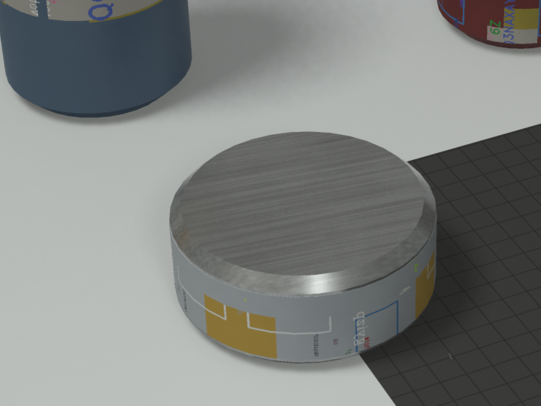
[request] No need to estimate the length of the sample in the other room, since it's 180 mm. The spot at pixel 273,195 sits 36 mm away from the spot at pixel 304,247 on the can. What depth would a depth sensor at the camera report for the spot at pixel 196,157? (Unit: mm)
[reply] The range from the camera to the spot at pixel 196,157 is 843 mm.
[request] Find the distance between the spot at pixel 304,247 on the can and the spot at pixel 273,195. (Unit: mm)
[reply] The distance from the spot at pixel 304,247 on the can to the spot at pixel 273,195 is 36 mm.
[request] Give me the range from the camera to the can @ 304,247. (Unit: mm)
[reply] The depth of the can @ 304,247 is 715 mm.
